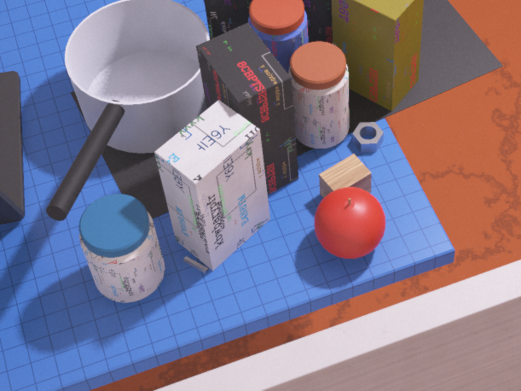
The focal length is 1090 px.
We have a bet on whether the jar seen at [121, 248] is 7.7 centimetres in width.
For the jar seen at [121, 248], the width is 7.4 centimetres.
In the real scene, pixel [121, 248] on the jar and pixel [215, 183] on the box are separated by 11.4 centimetres, point to point.
